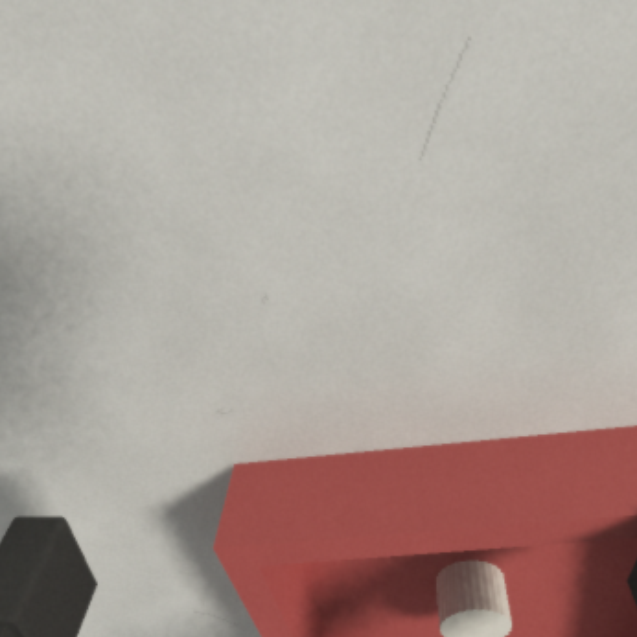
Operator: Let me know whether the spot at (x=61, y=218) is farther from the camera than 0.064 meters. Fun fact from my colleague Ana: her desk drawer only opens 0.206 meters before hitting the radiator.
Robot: yes
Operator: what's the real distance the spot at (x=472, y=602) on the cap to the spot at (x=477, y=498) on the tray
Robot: 0.037 meters
